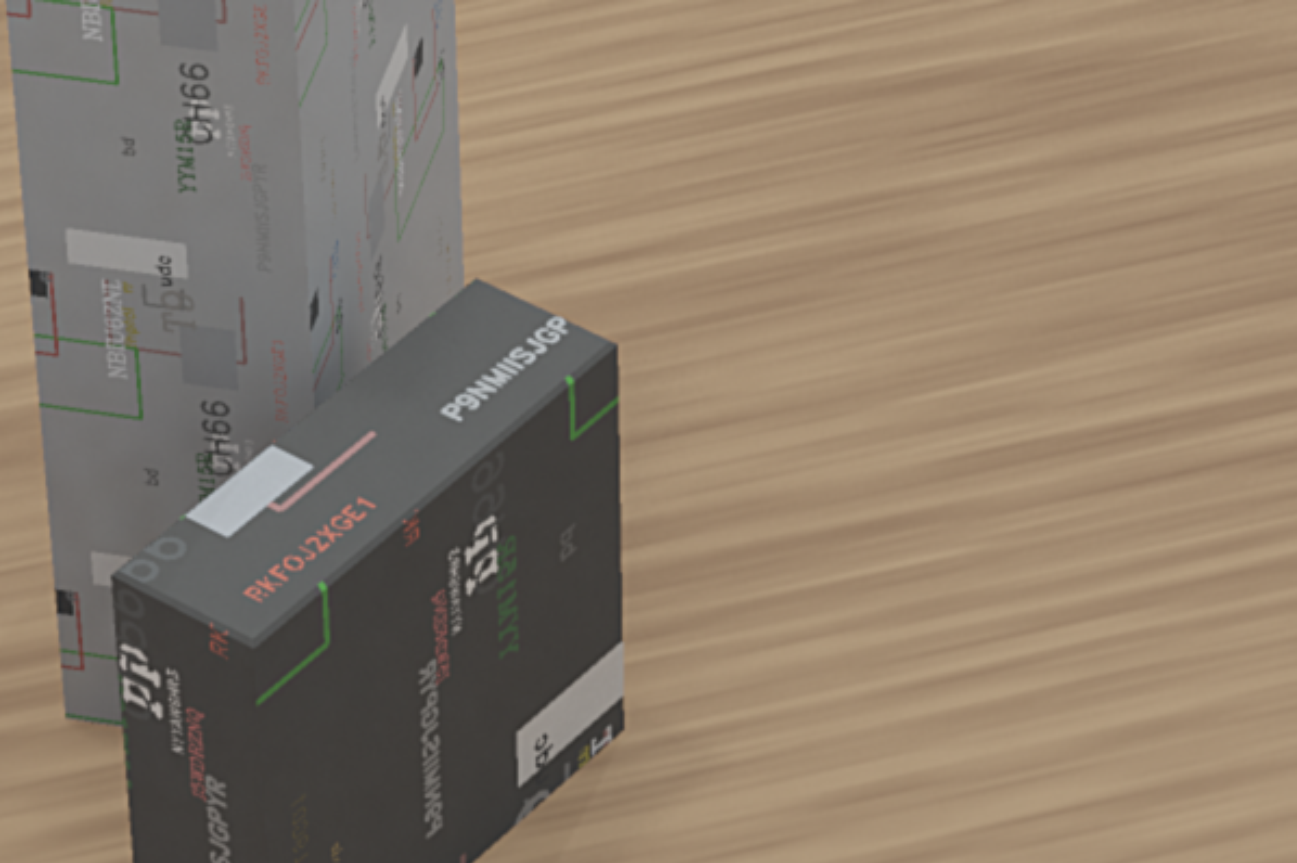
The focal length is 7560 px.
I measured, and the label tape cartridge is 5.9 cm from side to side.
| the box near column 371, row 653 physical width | 9.6 cm |
